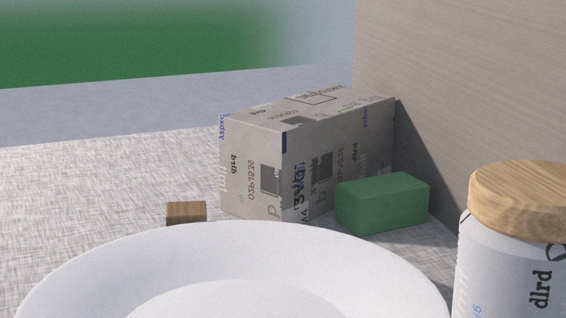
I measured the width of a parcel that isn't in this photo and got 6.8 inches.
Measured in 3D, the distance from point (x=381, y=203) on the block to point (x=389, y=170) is 3.9 inches.
